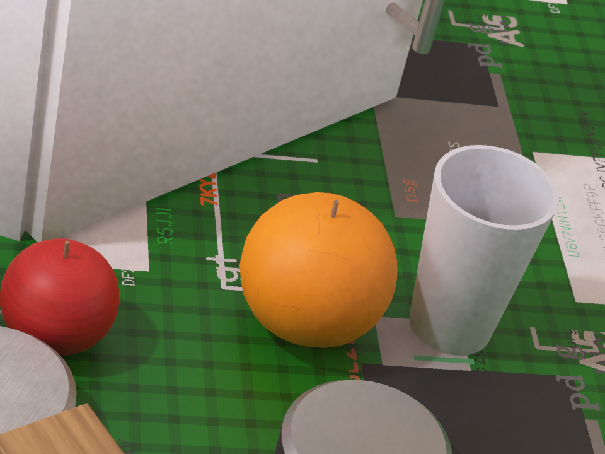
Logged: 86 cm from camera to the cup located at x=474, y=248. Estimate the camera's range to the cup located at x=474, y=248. From what you told me, 86 cm.
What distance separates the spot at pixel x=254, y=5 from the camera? The camera is 92 cm from the spot at pixel x=254, y=5.
